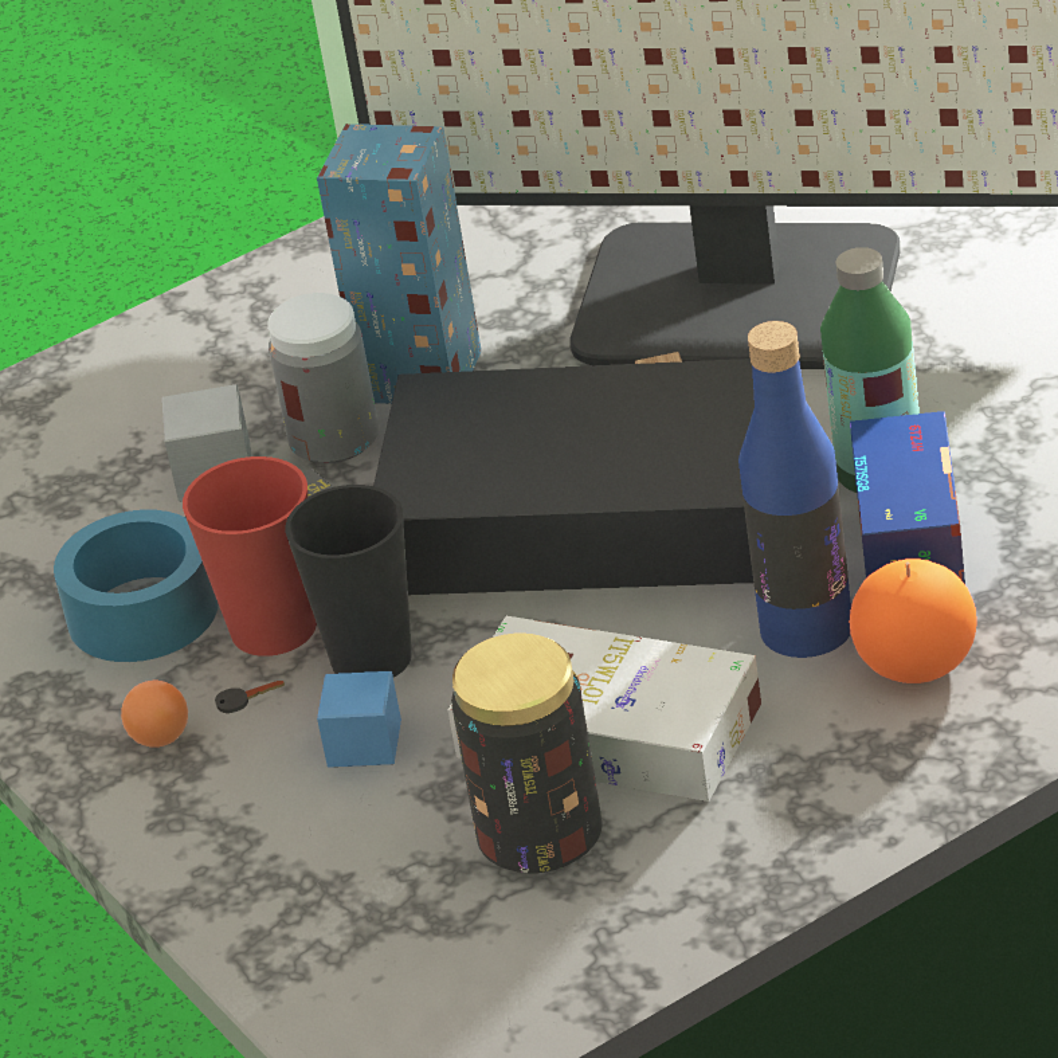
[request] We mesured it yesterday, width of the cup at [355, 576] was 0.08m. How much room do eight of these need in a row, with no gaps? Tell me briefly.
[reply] It works out to 0.64m.
